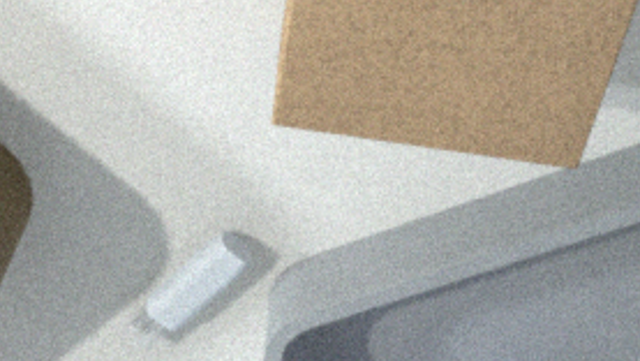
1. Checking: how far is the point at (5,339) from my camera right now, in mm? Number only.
361
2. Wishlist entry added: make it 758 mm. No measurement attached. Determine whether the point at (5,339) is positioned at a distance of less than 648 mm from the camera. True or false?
true
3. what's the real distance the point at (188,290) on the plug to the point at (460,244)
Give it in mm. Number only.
93
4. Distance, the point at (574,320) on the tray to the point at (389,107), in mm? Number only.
143
